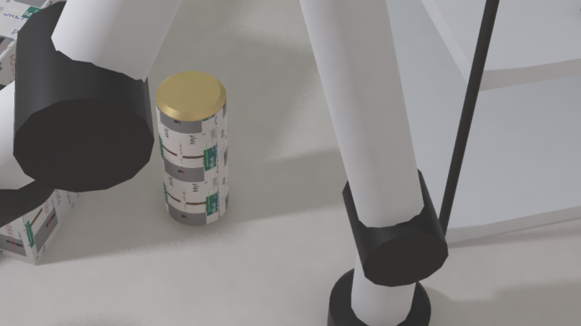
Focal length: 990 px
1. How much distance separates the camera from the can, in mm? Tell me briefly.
The can is at a depth of 746 mm.
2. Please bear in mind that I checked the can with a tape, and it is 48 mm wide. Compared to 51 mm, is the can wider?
No.
